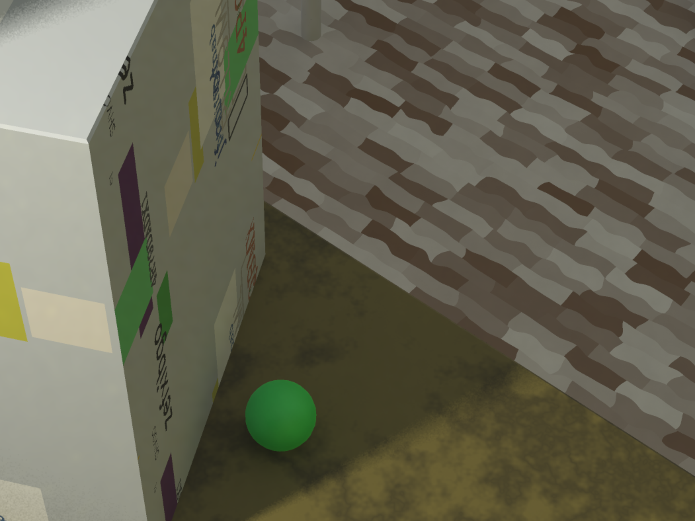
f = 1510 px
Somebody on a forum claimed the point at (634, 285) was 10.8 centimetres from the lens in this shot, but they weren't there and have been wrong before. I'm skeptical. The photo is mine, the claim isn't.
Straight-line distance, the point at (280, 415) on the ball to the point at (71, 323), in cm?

14

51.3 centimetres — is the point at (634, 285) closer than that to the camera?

no

